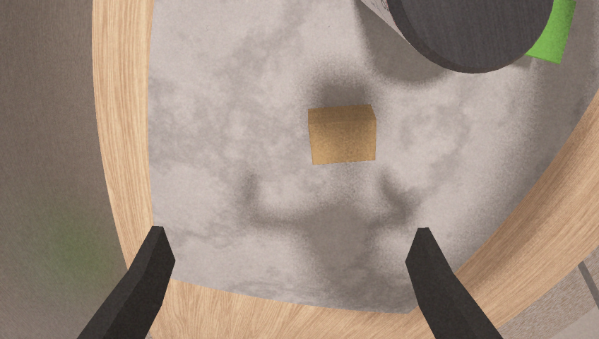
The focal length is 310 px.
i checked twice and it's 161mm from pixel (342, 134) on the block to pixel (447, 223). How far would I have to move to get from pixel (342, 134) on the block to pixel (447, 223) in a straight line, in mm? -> 161mm
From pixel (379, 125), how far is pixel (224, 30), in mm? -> 120mm
